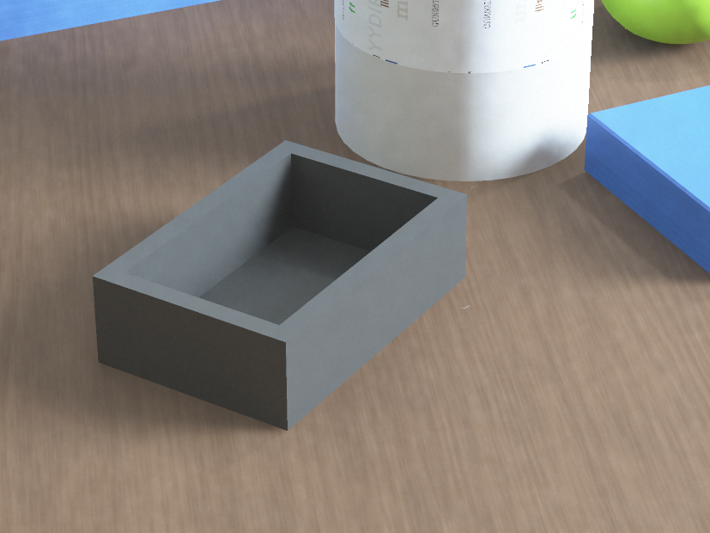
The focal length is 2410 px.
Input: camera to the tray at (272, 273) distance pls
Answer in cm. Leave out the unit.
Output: 74.8
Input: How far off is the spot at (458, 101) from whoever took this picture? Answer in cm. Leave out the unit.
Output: 79
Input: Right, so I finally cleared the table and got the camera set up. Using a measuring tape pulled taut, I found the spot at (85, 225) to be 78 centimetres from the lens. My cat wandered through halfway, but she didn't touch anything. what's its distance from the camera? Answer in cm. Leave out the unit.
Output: 78
